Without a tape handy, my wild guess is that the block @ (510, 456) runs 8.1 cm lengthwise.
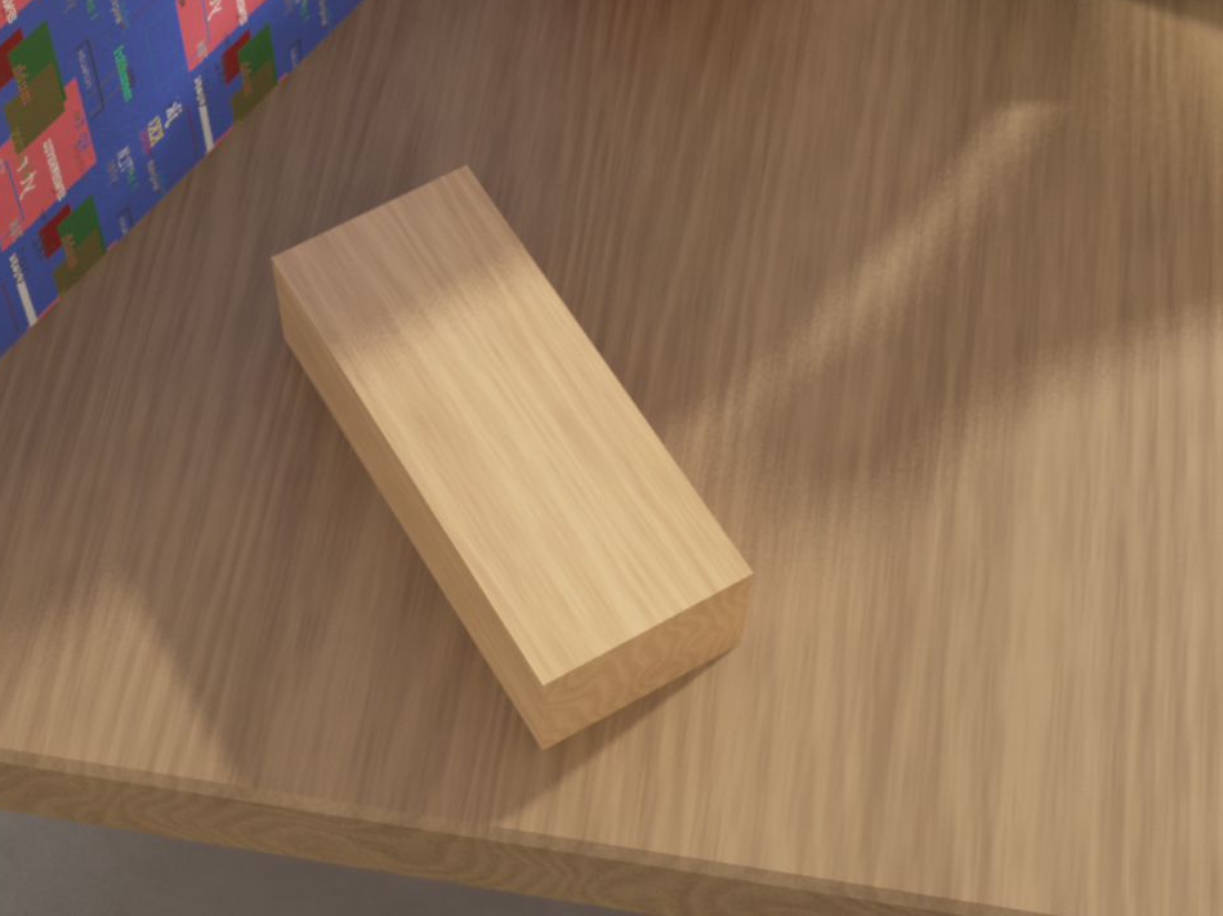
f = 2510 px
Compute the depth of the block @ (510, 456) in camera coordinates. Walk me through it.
True span ~ 10.7 cm
Edges: (366, 212), (661, 684)
Span in pixels = sqrt((661 - 366)**2 + (684 - 212)**2) = 557 px
Depth = focal length * true span / span in pixels = 2510 * 10.7 / 557 = 48.2 cm
